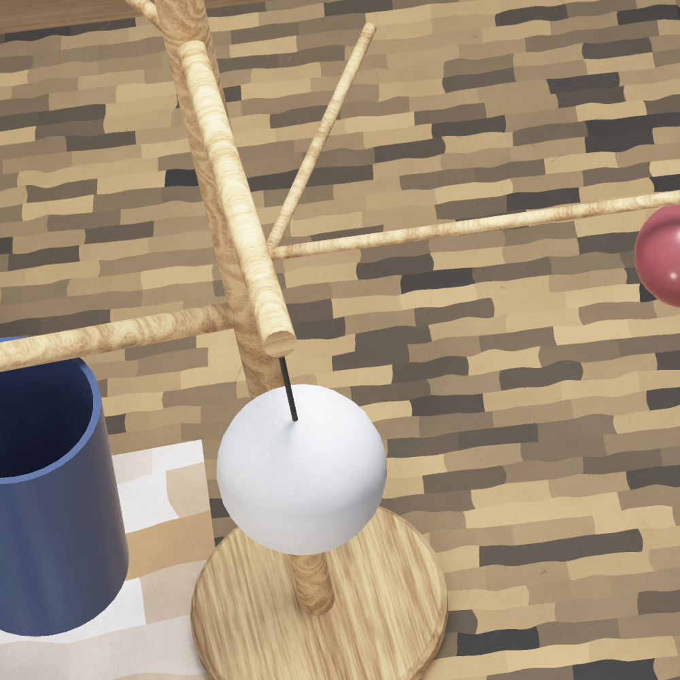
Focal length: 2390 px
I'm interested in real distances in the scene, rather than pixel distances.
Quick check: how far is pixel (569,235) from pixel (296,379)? About 0.173 m.
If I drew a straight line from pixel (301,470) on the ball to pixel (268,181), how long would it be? About 0.611 m.
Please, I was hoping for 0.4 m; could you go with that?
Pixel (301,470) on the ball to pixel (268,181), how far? About 0.611 m.
